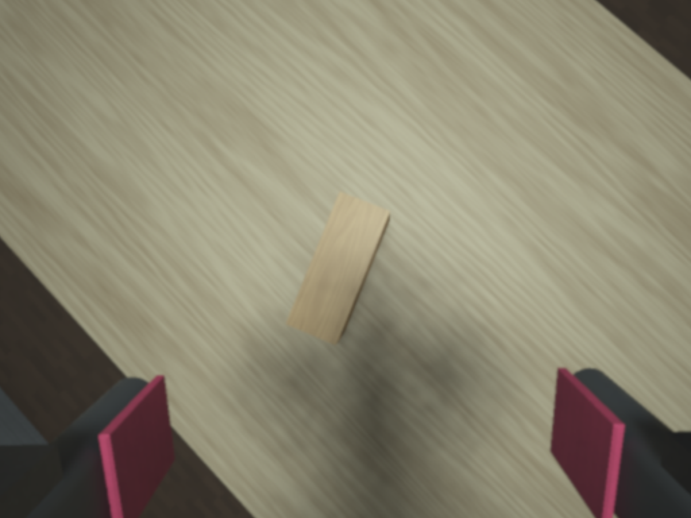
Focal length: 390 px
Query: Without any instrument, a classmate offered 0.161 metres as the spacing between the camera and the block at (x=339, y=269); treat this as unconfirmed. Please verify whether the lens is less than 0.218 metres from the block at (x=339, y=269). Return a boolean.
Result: False
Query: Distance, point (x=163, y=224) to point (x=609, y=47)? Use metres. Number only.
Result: 0.451
